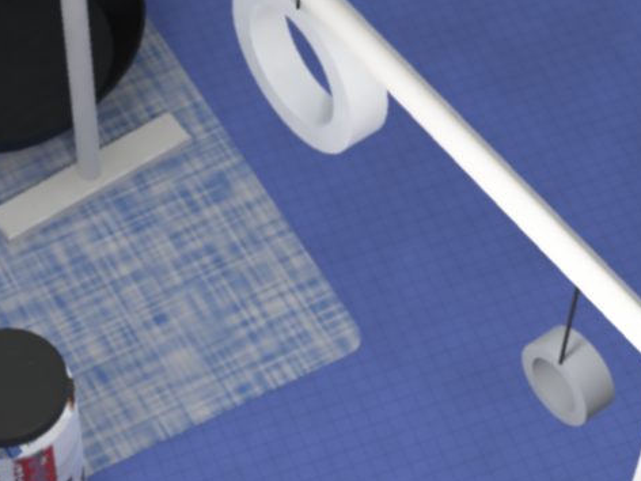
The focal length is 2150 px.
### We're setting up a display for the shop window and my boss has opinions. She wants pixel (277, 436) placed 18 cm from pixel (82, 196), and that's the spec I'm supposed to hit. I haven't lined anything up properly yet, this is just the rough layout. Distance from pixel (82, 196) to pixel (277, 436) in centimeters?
23.8

